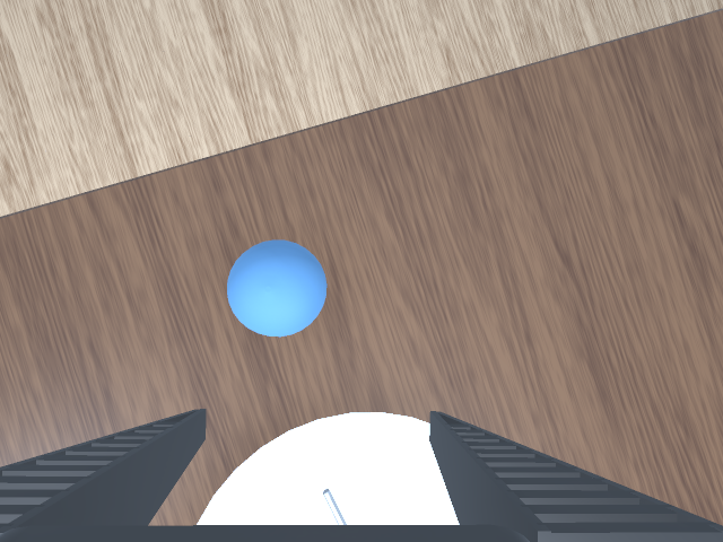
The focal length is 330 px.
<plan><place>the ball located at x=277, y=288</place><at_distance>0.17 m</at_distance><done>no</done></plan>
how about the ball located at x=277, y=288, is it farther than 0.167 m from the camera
no
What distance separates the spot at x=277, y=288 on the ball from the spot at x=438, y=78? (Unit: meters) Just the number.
1.191
